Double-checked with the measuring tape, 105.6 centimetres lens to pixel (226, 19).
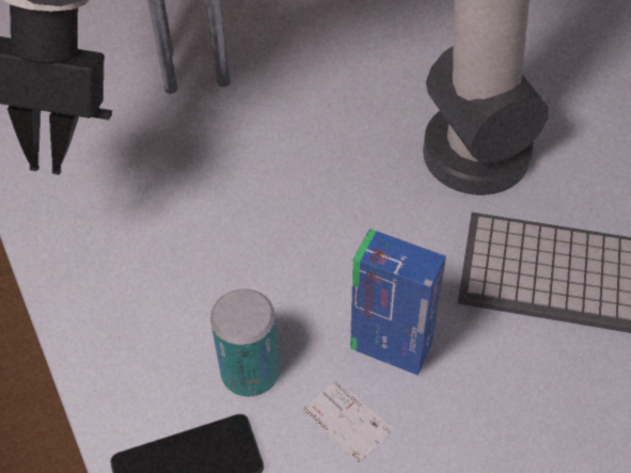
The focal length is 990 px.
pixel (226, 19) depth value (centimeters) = 105.6
